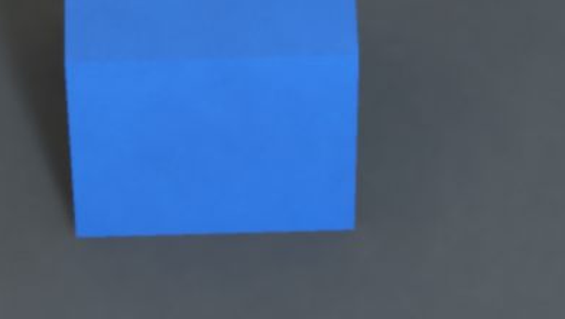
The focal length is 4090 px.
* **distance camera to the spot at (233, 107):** 62.1 cm
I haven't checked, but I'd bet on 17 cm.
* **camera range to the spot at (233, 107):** 62.1 cm
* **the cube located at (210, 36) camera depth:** 61.4 cm
